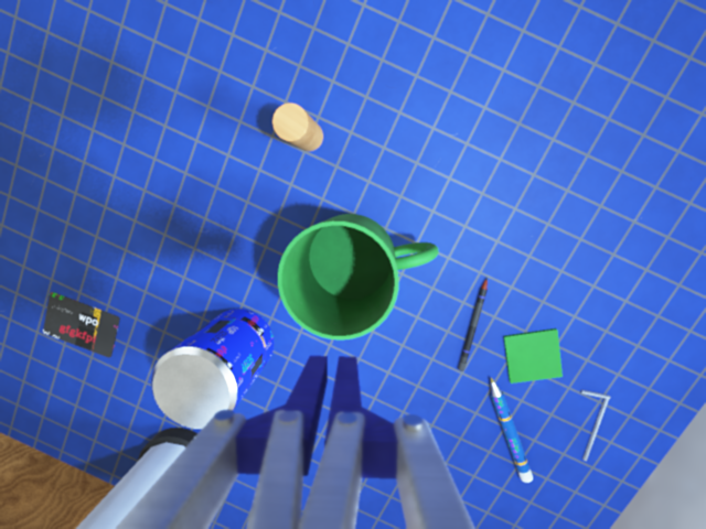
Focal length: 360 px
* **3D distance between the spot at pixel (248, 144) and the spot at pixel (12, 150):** 25.9 cm
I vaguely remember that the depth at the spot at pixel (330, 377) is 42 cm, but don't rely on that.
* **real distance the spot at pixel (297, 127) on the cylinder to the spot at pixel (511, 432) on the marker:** 36.9 cm
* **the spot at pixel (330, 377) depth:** 40.6 cm
